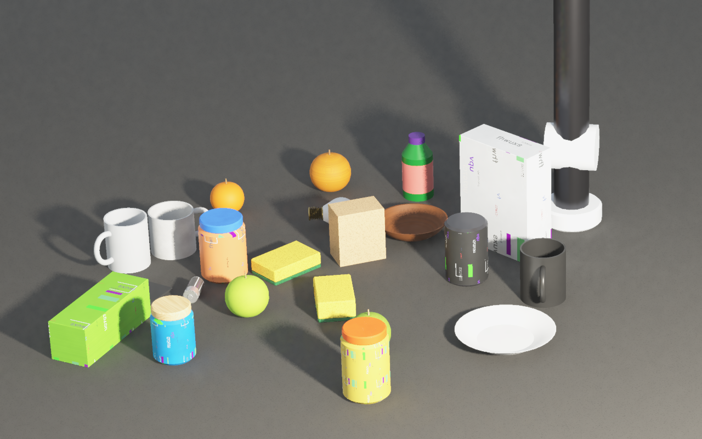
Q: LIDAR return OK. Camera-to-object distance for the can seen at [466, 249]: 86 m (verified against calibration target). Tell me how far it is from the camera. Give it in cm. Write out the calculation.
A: 86 m can't be right, so I'll go by the picture.
Physical span ≈ 7.3 cm
Edges: (444, 249), (487, 249)
Apparent span = 487 - 444 = 43 px
Focal length ≈ 2430 px
Distance = focal length * physical span / apparent span = 2430 * 7.3 / 43 = 412.5 cm
